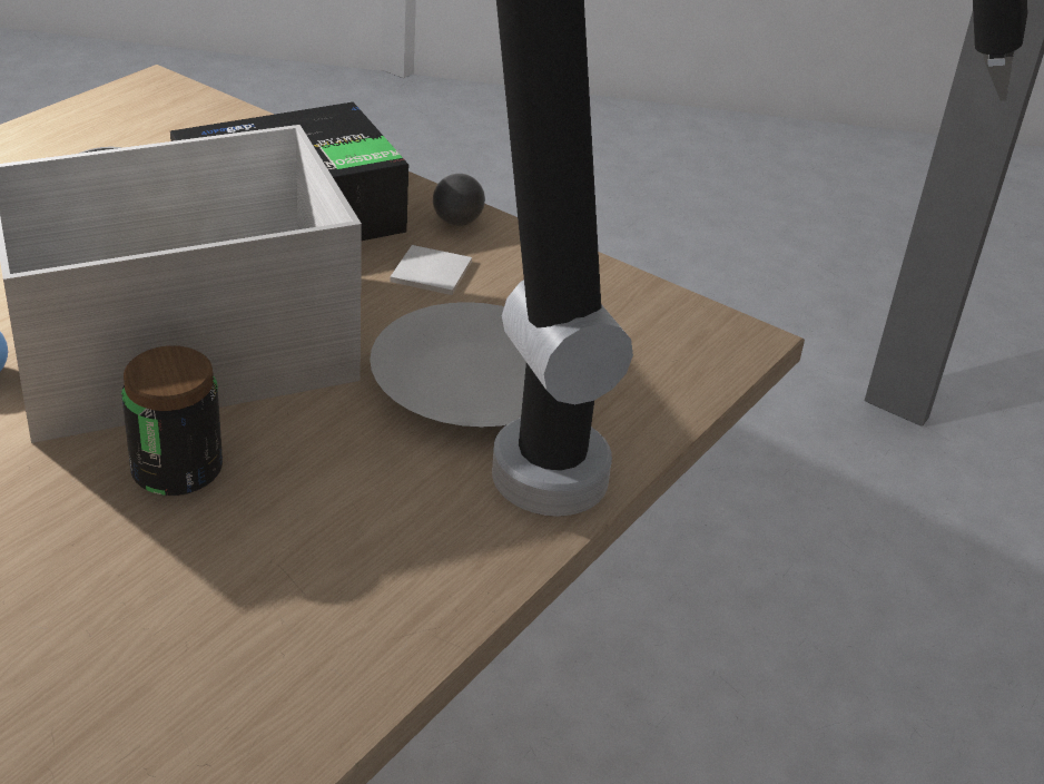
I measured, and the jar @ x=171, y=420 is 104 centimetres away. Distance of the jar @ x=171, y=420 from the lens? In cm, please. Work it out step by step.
Depth ~ 104.0 cm (your figure)
So the depth is 104.0 cm.
